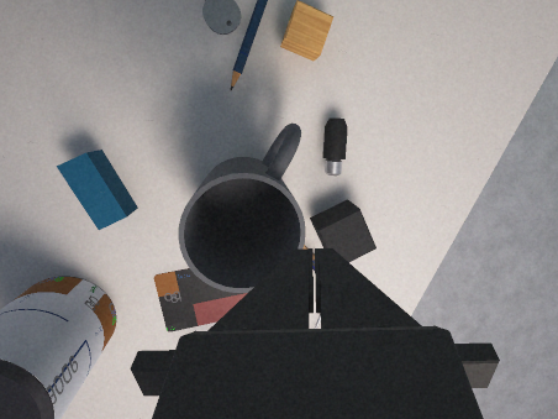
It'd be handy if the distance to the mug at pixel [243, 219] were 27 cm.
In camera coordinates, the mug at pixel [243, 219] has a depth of 30.7 cm.
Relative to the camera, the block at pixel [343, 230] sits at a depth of 28.2 cm.
